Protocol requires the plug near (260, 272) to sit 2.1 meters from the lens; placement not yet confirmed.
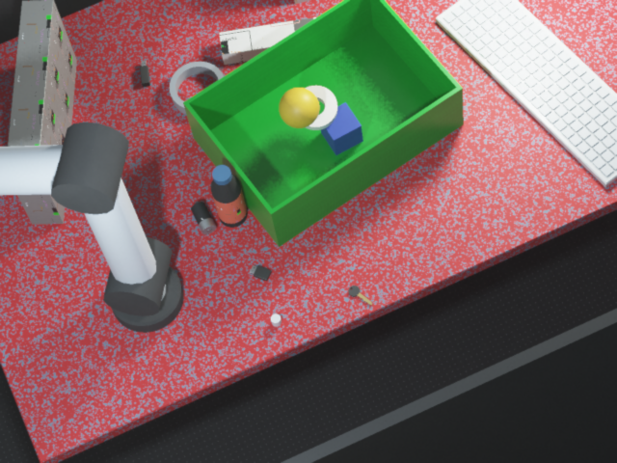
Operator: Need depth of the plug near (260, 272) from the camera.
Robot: 2.9 meters
